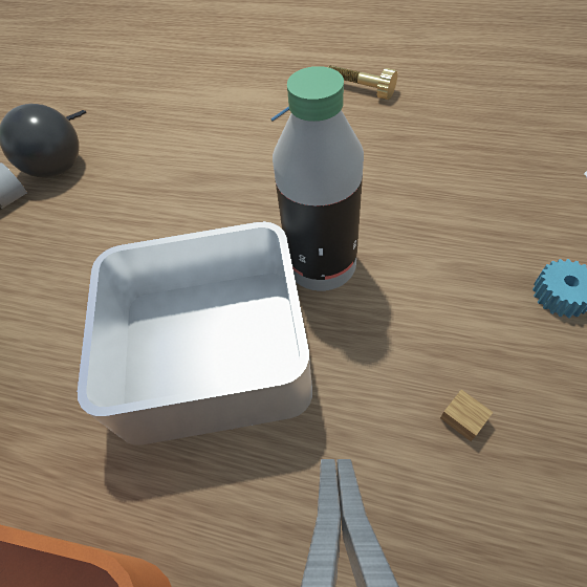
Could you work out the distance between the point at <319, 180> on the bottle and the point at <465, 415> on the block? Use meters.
0.168

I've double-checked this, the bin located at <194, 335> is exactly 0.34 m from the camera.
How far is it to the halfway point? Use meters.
0.17

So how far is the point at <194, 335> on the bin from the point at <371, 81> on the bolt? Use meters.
0.332

